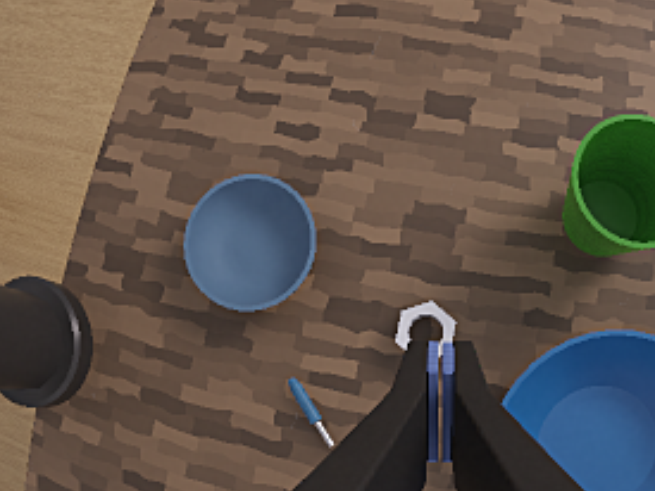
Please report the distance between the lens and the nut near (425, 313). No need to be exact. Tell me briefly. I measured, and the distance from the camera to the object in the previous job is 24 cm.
Approximately 36 cm.
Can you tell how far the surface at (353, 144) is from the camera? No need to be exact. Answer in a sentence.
The depth is 40 cm.
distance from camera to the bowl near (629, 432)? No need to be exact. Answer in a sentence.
I'd say 34 cm.
